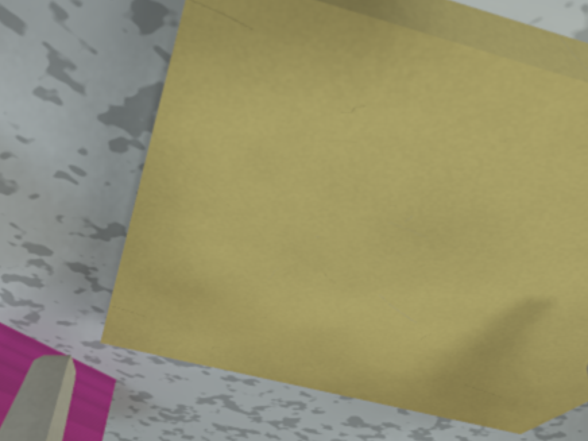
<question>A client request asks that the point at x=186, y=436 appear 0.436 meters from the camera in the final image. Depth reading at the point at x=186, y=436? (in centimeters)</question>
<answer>23.9 cm</answer>
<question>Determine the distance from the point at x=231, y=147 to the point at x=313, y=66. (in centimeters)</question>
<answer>2 cm</answer>
